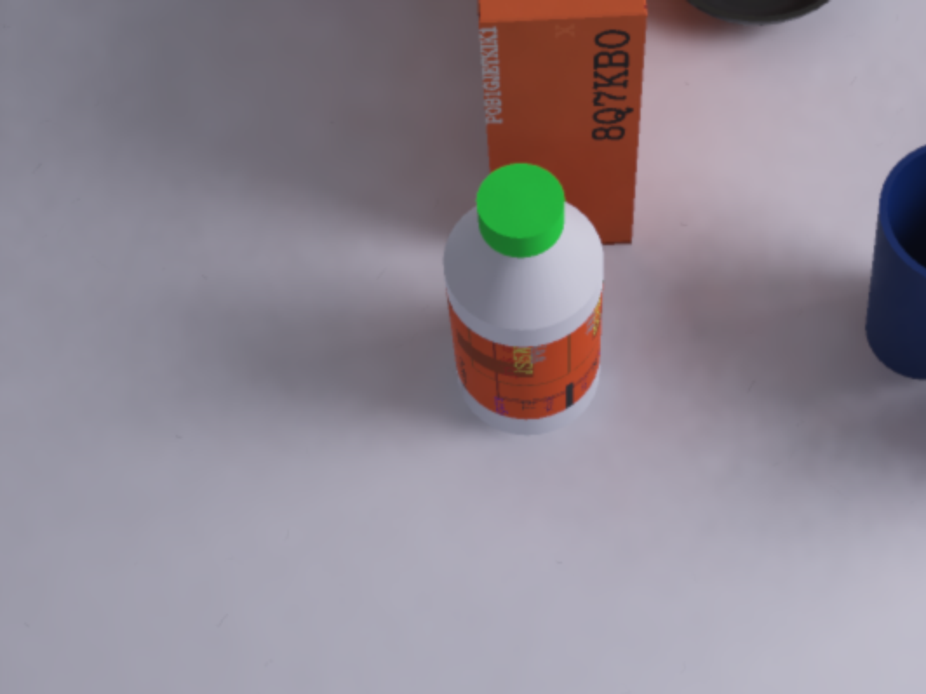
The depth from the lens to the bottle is 22.6 inches.
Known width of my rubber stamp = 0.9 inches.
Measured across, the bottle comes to 2.2 inches.
